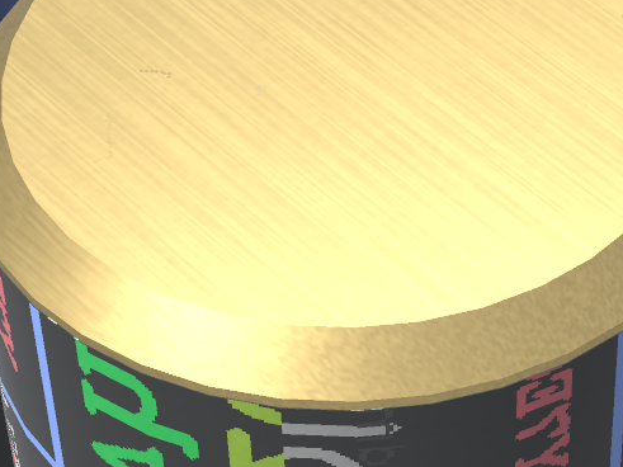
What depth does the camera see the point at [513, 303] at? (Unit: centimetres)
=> 20.7 cm
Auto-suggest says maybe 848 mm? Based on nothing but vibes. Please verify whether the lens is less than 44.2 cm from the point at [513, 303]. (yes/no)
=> yes
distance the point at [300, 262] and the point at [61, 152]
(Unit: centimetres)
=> 2.3 cm
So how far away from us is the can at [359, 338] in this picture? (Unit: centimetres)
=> 20.5 cm
